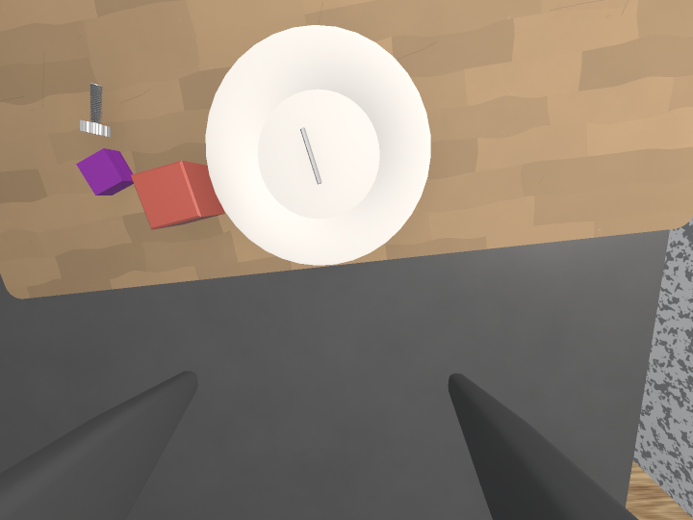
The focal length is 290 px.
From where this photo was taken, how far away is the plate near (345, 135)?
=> Its depth is about 0.234 m.
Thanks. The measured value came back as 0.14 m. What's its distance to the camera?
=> The answer is 0.14 m.
